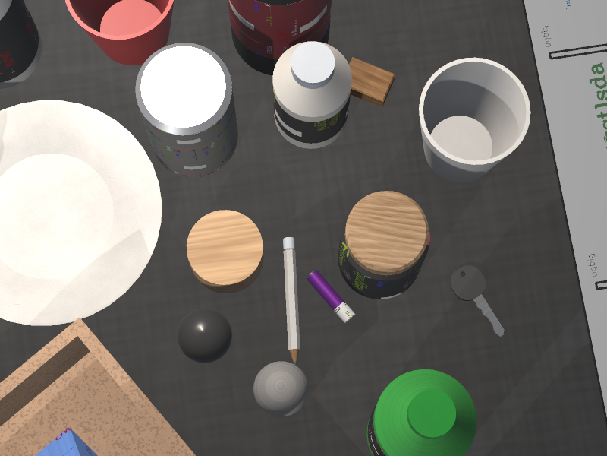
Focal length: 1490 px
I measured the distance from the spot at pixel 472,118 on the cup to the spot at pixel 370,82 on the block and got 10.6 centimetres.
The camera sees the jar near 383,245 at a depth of 130.7 centimetres.
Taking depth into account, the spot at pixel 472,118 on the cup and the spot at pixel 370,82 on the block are 10.6 centimetres apart.
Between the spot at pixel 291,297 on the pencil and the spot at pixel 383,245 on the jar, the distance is 14.6 centimetres.
